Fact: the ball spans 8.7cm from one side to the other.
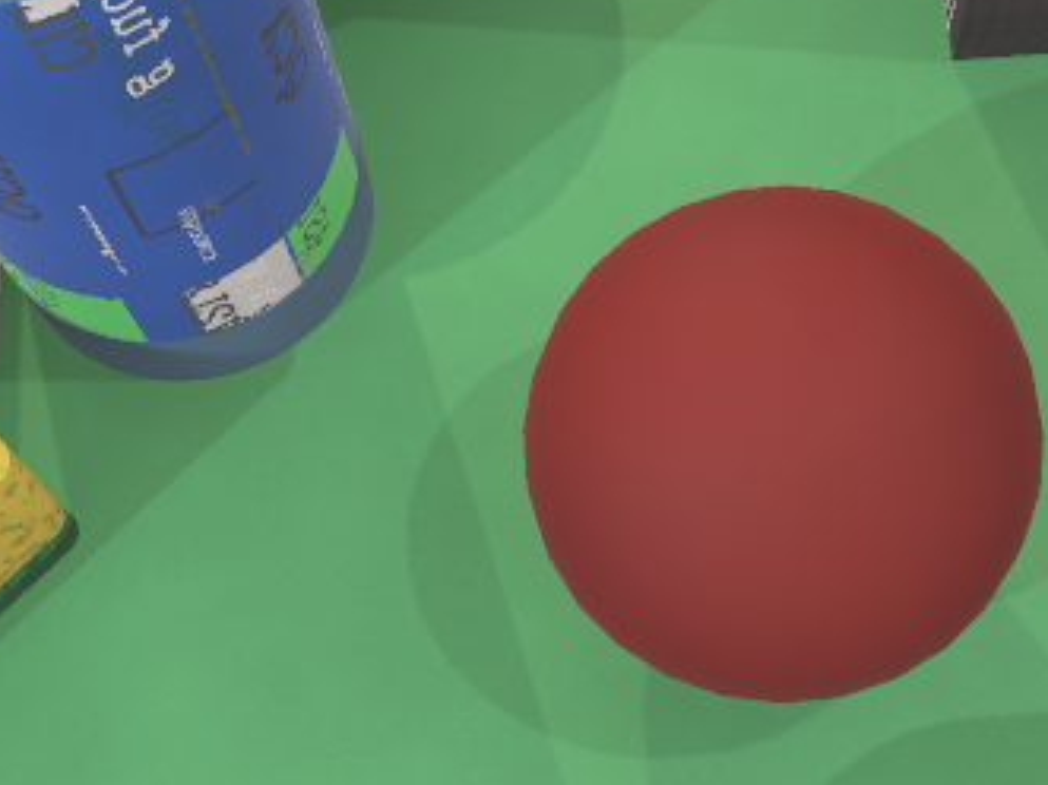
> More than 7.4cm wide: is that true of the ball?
Yep.
